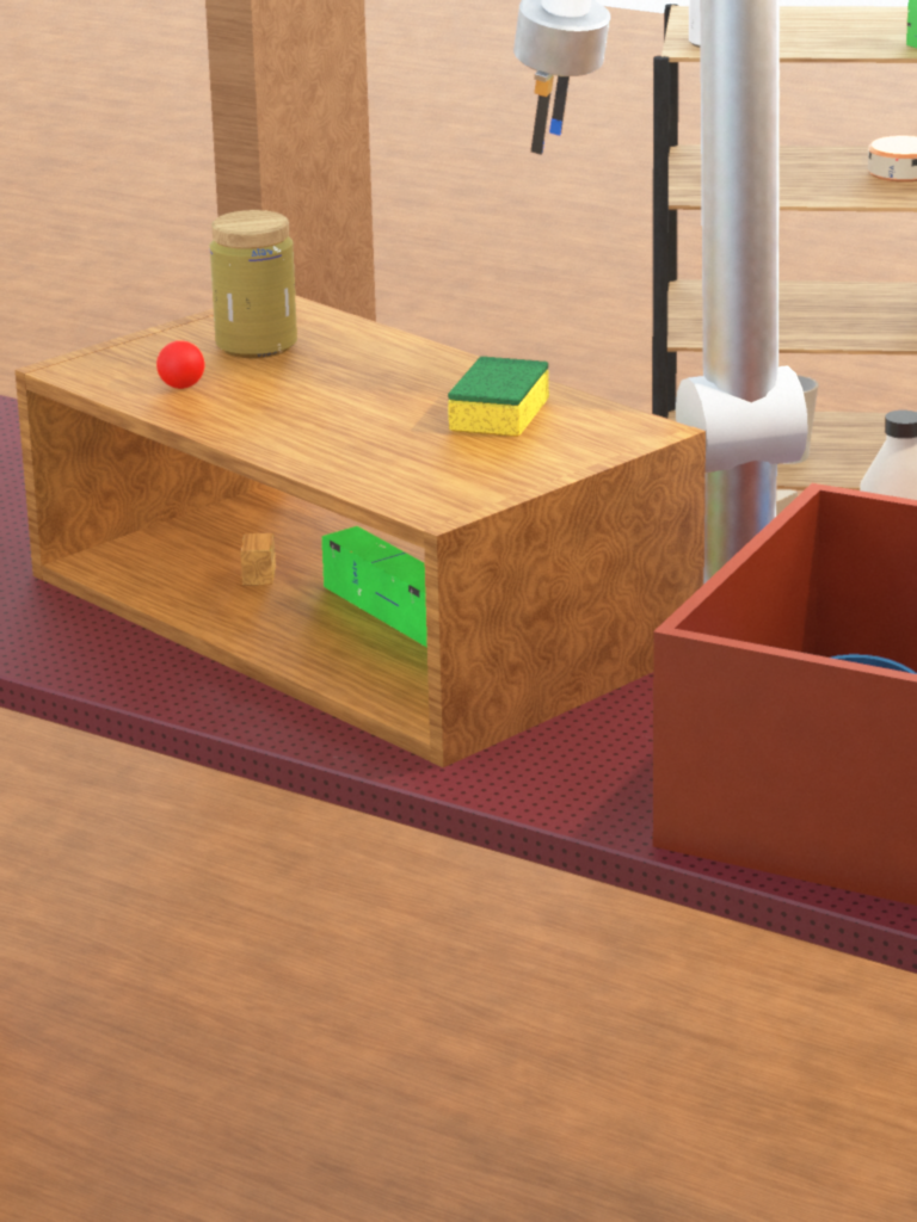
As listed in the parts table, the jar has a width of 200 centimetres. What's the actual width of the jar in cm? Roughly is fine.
200 centimetres can't be right. It looks like about 7 centimetres.
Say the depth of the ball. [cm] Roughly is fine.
around 249 centimetres
